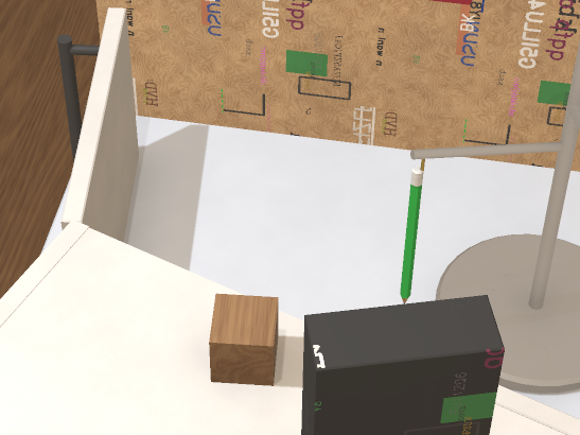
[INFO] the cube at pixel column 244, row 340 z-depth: 0.89 m.
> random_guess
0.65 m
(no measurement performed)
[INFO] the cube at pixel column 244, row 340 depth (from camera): 0.89 m.
